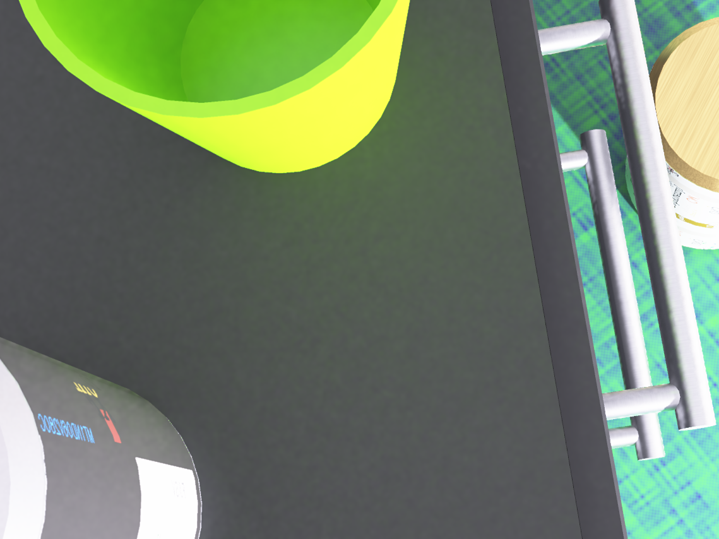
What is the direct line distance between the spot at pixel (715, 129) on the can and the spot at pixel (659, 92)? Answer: approx. 1 inch
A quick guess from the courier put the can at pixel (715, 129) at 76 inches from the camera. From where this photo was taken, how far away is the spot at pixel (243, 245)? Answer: approx. 13.8 inches
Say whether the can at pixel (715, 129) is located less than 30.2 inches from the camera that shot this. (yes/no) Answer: yes
